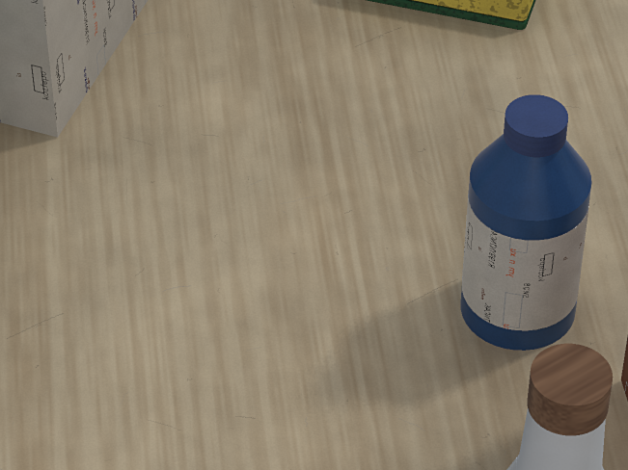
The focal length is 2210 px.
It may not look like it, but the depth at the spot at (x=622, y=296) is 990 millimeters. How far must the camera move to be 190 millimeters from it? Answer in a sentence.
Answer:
Going by the figure you gave, it's 800 millimeters.
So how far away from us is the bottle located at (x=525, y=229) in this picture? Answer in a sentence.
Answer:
The depth is 914 millimeters.
